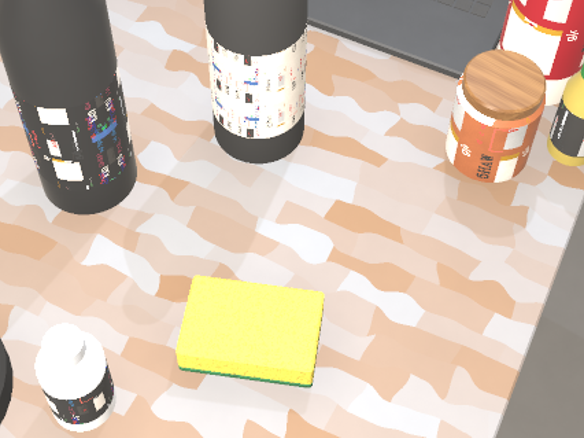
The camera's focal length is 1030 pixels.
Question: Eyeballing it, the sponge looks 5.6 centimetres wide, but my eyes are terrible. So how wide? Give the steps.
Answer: Distance ≈ 85.0 cm
Edge pixels: (243, 377), (256, 283)
Apparent span = √((256 - 243)² + (377 - 283)²) = 95 px
Real span = distance × apparent span / focal length = 85.0 × 95 / 1030 = 7.8 cm
